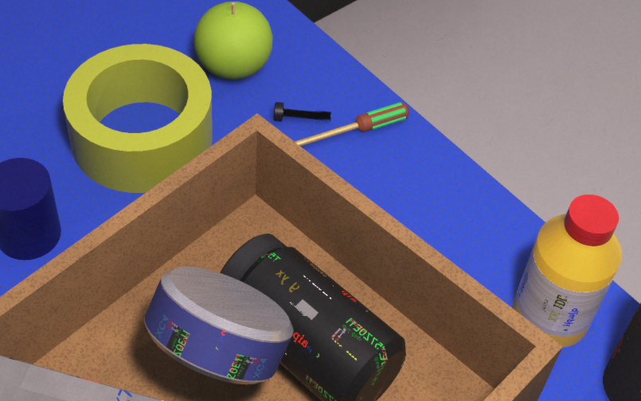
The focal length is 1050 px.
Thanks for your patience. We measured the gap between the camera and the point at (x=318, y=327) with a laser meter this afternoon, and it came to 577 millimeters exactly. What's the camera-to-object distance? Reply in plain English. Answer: Based on your figure, 577 millimeters.
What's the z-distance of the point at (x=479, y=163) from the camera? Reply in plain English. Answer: The camera is 1678 millimeters from the point at (x=479, y=163).
